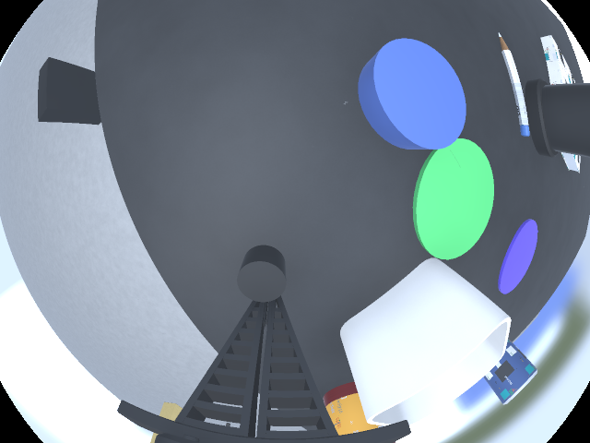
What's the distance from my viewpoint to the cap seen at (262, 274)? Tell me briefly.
9.8 centimetres or so.
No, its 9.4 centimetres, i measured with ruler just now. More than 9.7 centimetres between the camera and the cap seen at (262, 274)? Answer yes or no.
No
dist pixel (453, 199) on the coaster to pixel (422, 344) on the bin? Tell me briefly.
Straight line: 8.8 centimetres.
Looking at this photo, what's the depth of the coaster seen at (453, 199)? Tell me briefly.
Depth: 10.5 centimetres.
